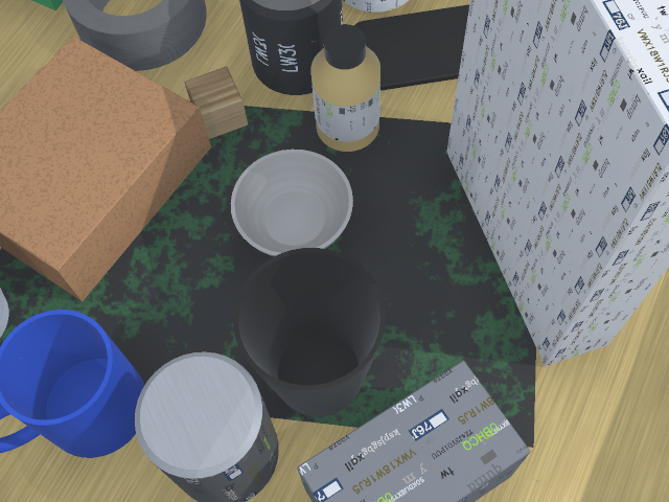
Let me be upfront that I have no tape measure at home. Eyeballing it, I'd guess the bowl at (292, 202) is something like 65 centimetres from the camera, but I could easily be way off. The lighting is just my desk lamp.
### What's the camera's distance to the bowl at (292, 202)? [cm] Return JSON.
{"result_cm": 67}

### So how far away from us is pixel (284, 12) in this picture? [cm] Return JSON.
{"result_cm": 62.7}

